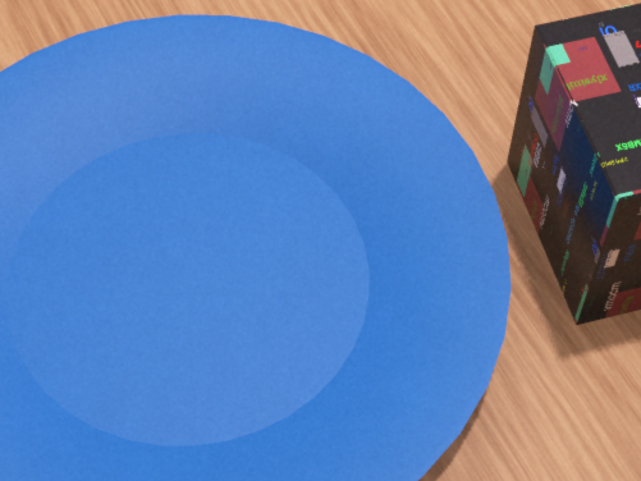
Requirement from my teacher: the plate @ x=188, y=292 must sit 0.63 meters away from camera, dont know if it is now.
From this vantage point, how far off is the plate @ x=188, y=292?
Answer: approx. 0.467 meters
